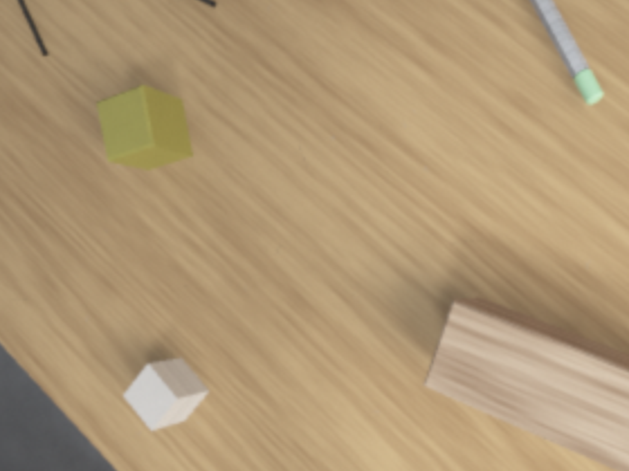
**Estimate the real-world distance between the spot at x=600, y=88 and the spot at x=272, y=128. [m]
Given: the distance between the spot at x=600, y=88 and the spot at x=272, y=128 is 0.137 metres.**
0.137

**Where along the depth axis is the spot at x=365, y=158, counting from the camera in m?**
0.275

